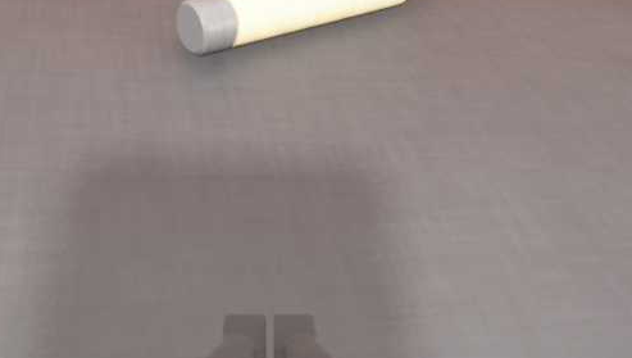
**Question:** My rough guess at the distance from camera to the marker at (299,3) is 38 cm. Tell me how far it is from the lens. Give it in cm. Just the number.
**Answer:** 20.4

